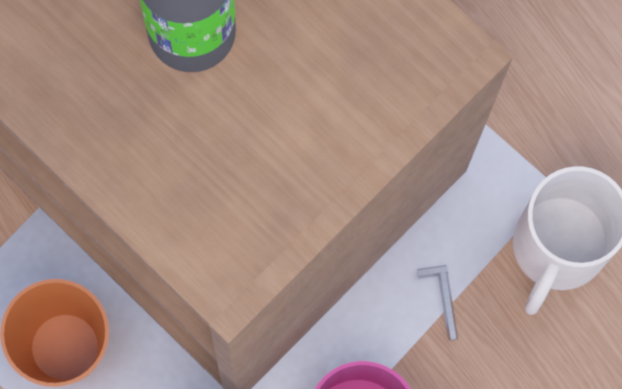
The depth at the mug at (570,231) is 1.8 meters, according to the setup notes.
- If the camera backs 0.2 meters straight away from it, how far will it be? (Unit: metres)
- 2 meters
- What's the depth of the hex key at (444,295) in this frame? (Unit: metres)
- roughly 1.8 meters
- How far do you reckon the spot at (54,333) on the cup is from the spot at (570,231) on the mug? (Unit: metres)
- roughly 0.4 meters
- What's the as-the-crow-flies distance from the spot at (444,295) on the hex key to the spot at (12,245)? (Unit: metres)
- roughly 0.4 meters
